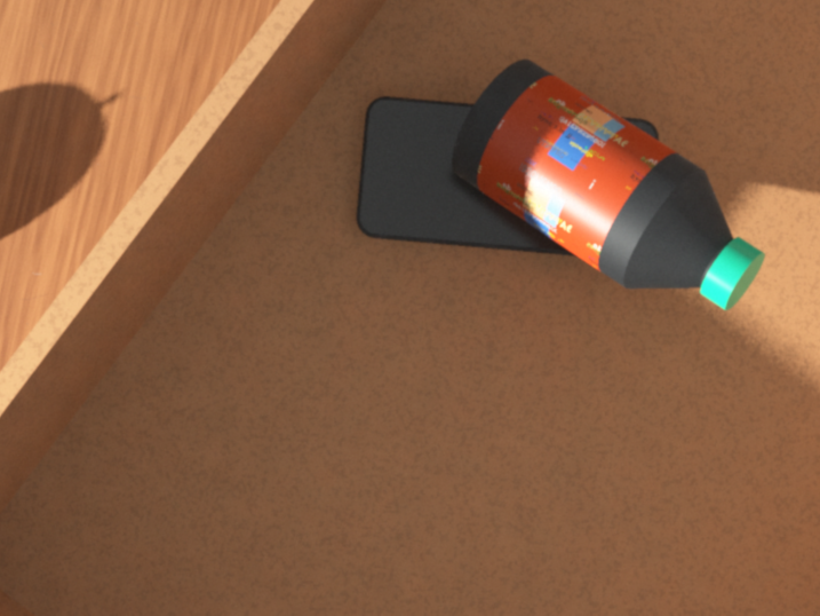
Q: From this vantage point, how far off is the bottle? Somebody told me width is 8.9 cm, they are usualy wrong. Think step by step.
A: Physical span ≈ 6.1 cm
Opposite edges: (574, 252), (650, 136)
Apparent span = sqrt((650 - 574)^2 + (252 - 136)^2) = 139 px
Focal length ≈ 1710 px
Distance = focal length * physical span / apparent span = 1710 * 6.1 / 139 = 75.0 cm
